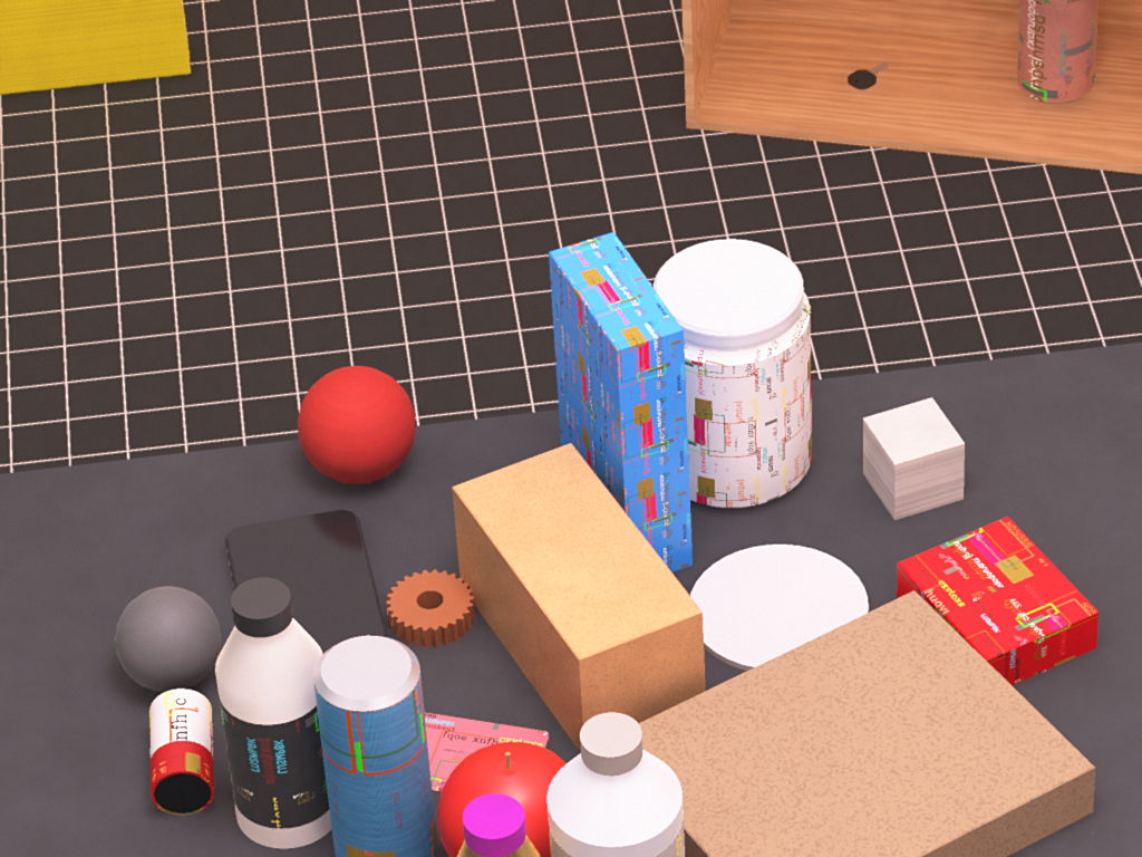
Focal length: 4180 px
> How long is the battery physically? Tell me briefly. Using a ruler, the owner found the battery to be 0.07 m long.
That's given as 0.07 m.
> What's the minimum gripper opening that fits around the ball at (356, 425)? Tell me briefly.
0.07 m
